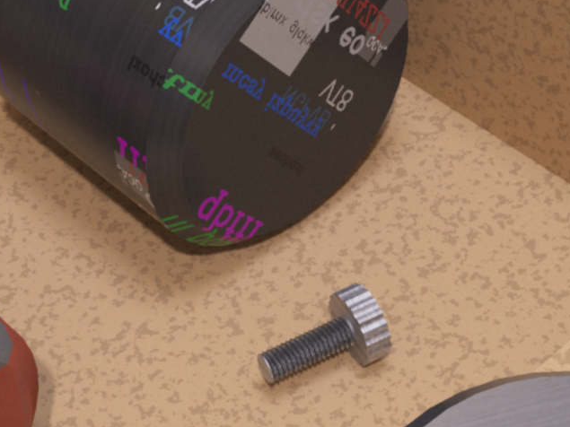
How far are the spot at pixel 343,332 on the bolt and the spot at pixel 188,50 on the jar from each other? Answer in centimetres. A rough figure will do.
around 8 cm
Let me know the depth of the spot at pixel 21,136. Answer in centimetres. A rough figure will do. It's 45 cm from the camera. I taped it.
45 cm
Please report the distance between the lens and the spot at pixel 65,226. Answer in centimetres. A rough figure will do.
around 42 cm
